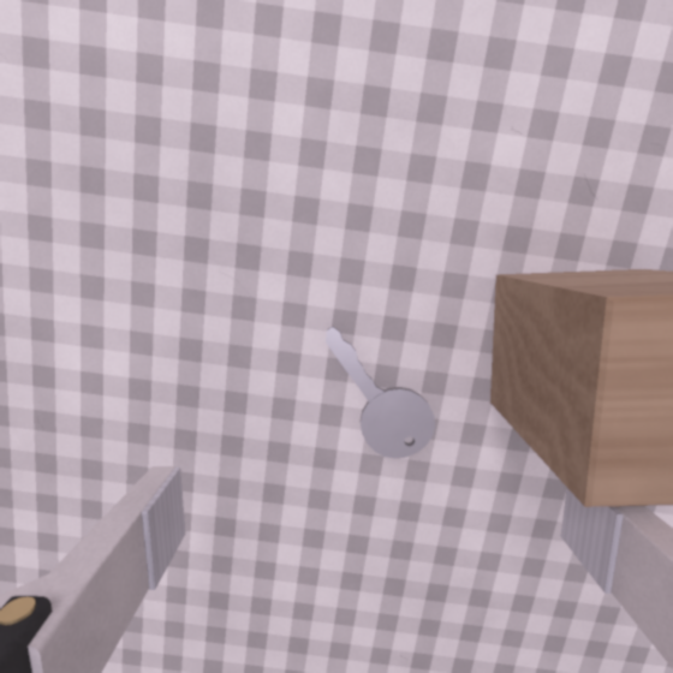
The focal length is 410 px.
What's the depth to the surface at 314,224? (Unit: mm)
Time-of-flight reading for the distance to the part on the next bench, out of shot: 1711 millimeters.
141

